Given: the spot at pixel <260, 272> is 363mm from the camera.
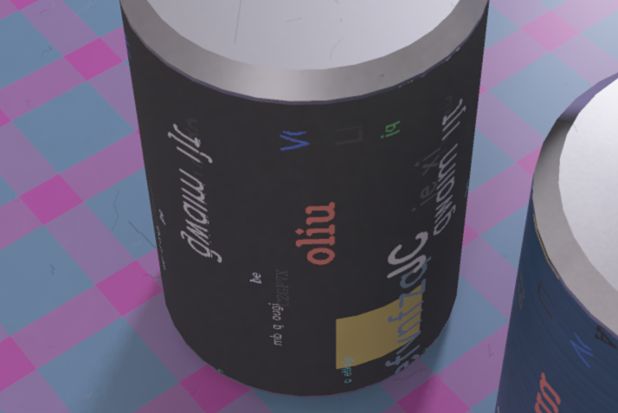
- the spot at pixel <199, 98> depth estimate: 321mm
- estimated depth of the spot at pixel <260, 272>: 363mm
